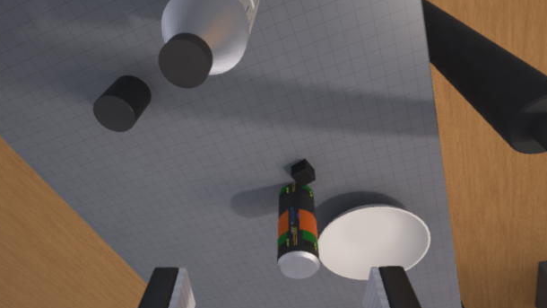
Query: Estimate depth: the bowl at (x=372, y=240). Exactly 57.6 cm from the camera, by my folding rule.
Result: 57.6 cm
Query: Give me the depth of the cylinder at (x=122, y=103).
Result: 37.7 cm
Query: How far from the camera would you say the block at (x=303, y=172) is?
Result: 46.9 cm
